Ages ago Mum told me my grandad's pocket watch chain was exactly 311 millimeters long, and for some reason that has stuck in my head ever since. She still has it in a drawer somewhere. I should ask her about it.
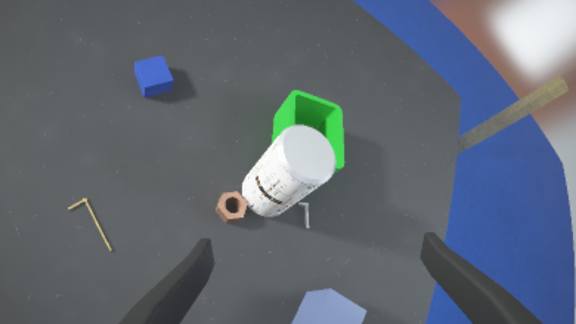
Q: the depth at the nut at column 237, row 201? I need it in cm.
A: Along the camera's viewing axis, the nut at column 237, row 201 is 37.4 centimeters out.
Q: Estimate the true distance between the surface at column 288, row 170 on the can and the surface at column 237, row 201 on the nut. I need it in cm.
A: From the surface at column 288, row 170 on the can to the surface at column 237, row 201 on the nut it is 11.2 centimeters.
